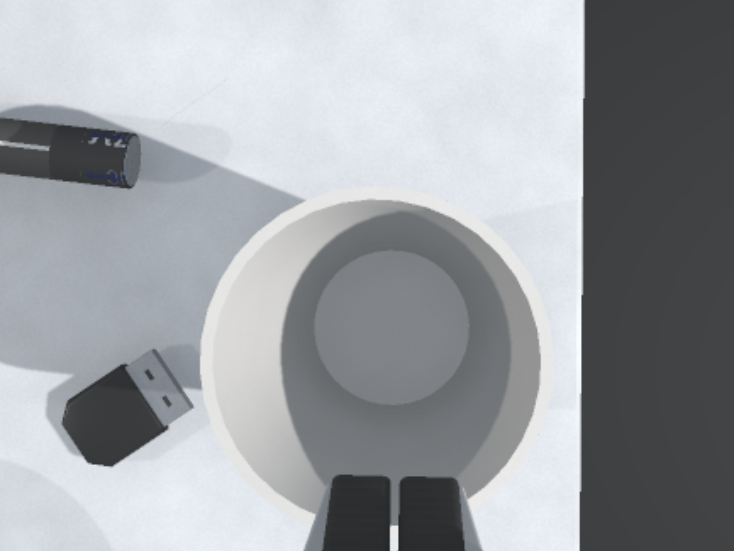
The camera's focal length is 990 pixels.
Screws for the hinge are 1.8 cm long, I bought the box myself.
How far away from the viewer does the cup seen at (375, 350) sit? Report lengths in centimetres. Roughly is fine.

The depth is 33 cm.

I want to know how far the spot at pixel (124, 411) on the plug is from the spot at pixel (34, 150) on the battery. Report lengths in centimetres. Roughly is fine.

Around 9 cm.

